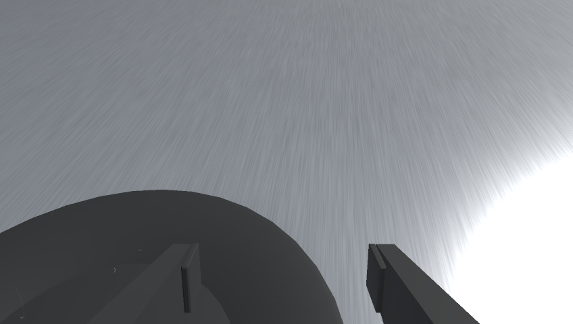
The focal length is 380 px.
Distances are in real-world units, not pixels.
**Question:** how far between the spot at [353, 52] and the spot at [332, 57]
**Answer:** 2.5 cm

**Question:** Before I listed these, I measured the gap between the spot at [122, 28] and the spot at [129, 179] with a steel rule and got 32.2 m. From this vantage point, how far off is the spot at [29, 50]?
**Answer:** 44.7 cm

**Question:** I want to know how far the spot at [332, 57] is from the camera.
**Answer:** 39.5 cm

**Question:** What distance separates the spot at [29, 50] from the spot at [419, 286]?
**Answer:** 50.8 cm

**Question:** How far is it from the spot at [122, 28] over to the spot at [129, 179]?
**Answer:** I think there's been a mix-up: it looks like 32.2 cm, not 32.2 m.

